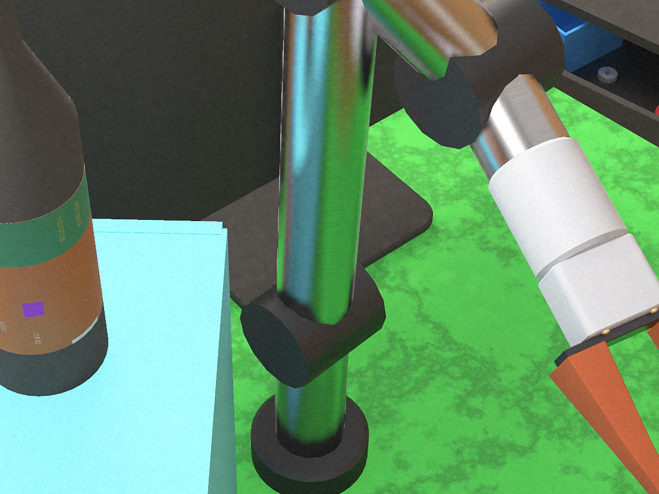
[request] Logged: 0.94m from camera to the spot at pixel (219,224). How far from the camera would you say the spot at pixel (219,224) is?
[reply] 0.94m.
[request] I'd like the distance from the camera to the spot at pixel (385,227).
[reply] Approx. 1.35m.
